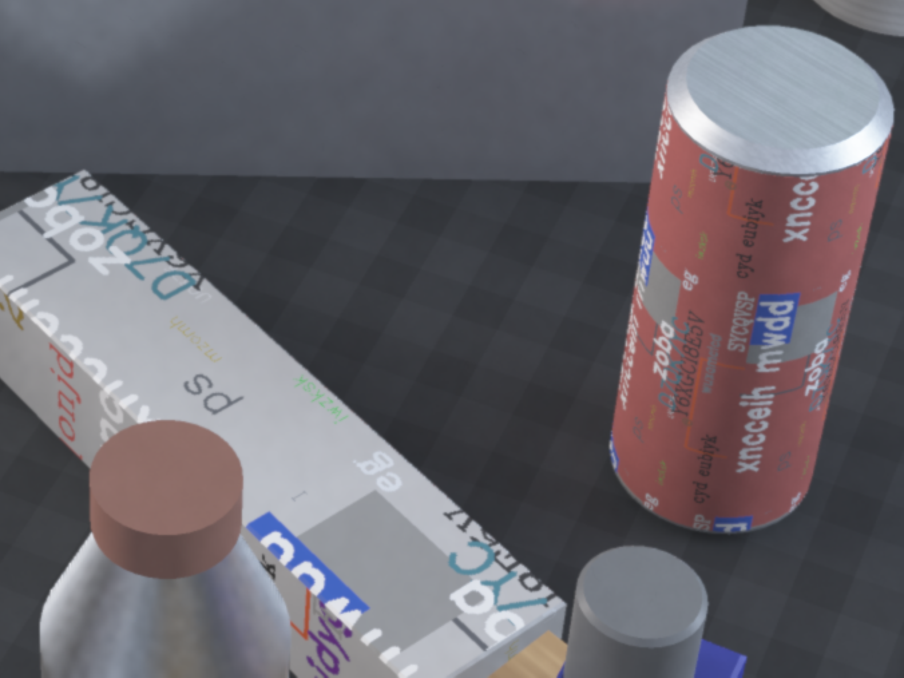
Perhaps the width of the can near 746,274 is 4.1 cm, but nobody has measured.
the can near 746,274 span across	5.2 cm.
